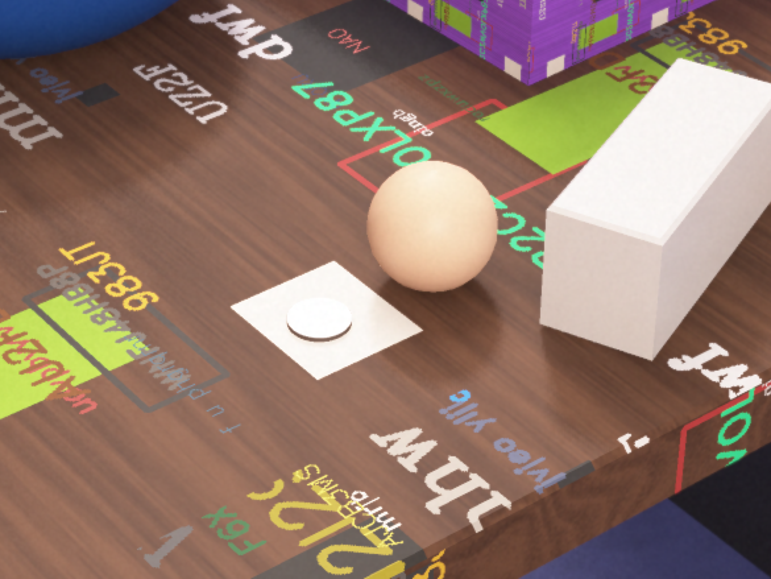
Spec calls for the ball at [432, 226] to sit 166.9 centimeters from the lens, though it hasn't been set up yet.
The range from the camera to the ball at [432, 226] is 76.9 centimeters.
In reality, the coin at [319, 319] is 1.9 centimeters wide.
